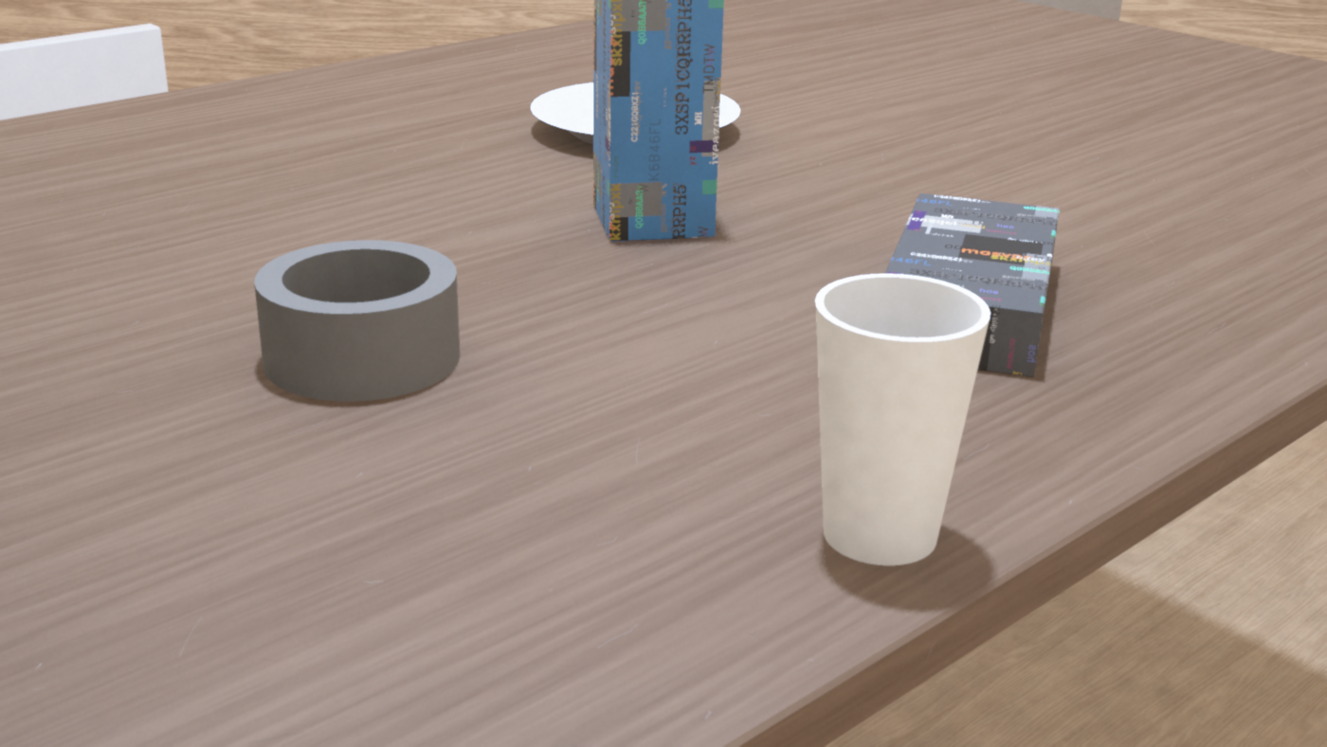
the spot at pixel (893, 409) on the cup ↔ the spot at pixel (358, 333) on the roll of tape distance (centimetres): 28.6
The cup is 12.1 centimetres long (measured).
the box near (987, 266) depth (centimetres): 83.4
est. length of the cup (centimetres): 12.1
